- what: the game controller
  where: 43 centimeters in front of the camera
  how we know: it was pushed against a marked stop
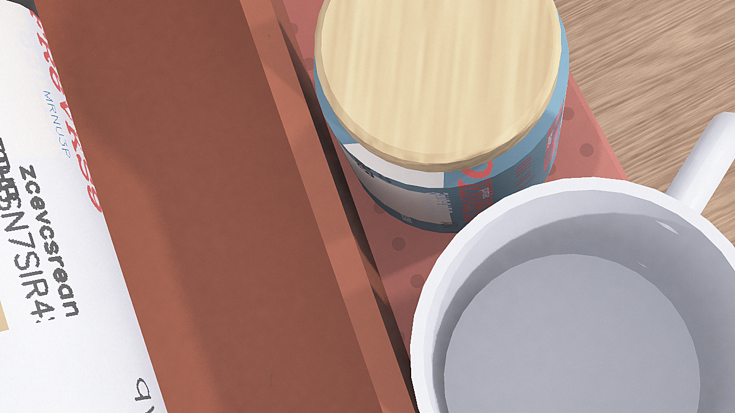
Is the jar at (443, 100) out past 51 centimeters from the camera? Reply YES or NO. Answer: NO
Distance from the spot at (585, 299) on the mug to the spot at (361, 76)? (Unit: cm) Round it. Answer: 12
